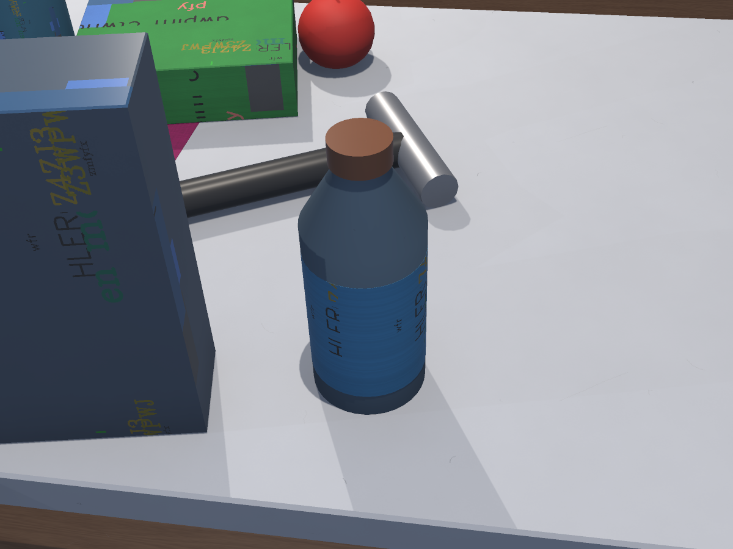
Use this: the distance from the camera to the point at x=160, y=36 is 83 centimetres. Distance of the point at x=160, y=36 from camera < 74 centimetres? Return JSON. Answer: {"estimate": false}
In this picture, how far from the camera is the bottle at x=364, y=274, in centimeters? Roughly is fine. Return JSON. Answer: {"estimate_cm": 49}
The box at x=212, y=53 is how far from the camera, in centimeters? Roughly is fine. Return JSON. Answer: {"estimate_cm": 80}
